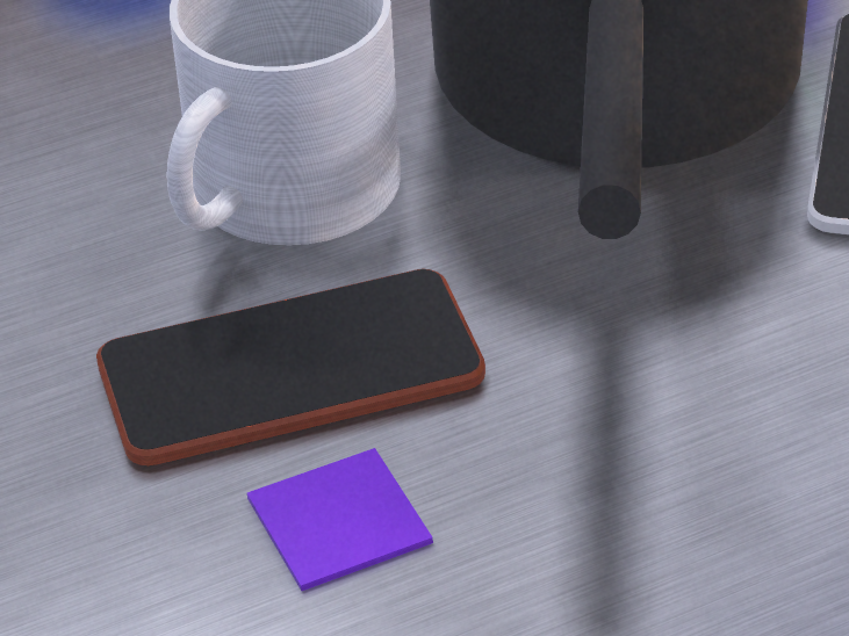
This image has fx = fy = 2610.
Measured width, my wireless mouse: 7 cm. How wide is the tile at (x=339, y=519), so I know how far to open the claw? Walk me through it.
Depth ≈ 96.0 cm
Endpoints: (273, 542), (403, 494)
Apparent span = √((403 − 273)² + (542 − 494)²) = 139 px
Physical span = depth × apparent span / focal length = 96.0 × 139 / 2610 = 5.1 cm
